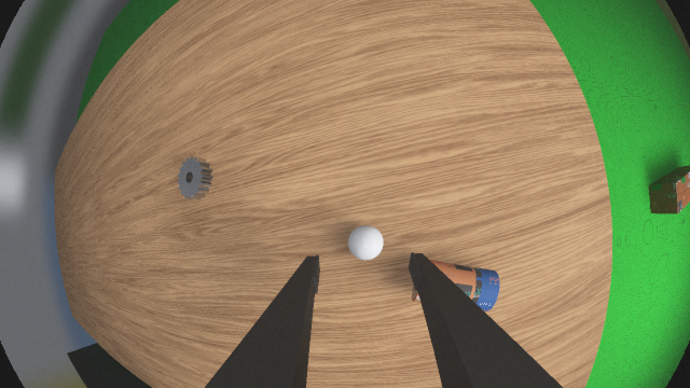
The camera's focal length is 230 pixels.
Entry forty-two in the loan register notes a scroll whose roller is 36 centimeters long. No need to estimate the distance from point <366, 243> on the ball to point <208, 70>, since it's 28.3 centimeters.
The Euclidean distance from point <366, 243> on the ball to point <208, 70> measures 28.3 centimeters.
